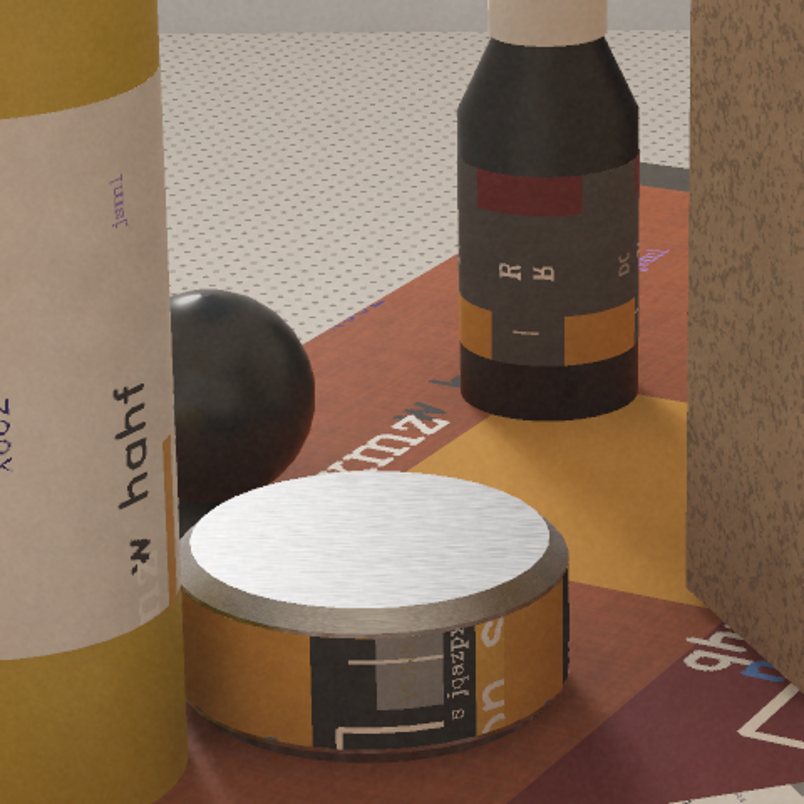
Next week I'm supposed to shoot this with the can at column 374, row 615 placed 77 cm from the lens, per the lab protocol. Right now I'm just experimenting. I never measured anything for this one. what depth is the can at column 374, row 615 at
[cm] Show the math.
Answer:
Physical size ≈ 8.2 cm
Opposite edges: (184, 623), (569, 611)
Apparent size = √((569 − 184)² + (623 − 611)²) = 385 px
Focal length ≈ 3880 px
Distance = focal length × physical size ÷ apparent size = 3880 × 8.2 ÷ 385 = 82.6 cm
